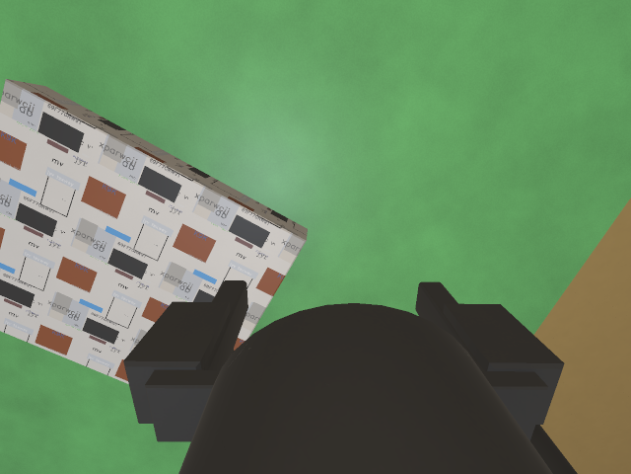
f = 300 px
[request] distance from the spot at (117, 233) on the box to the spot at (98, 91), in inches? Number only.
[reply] 3.3
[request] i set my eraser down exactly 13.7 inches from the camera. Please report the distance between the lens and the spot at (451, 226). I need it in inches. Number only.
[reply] 8
